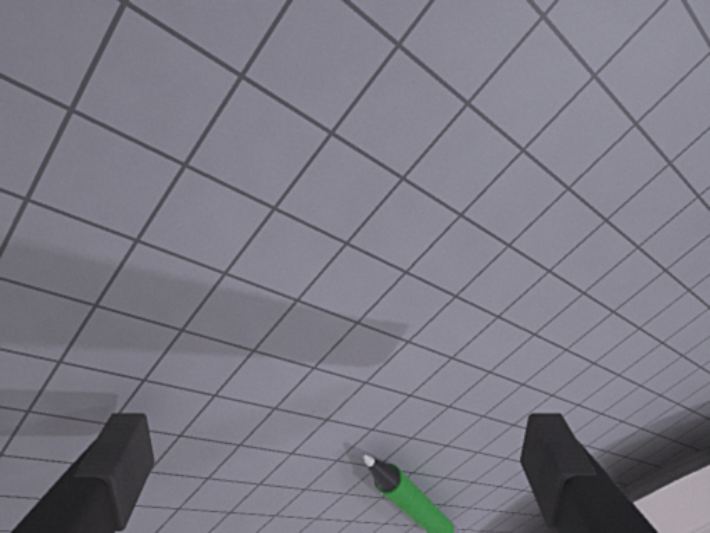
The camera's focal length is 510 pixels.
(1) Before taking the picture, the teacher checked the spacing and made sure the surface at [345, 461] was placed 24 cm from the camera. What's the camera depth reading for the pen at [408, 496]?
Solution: That's 25.2 cm.
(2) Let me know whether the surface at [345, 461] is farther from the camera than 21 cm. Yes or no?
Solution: yes
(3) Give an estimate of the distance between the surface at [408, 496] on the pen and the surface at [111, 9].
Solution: I get 23.5 cm.
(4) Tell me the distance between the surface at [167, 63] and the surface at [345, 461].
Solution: I get 19.1 cm.
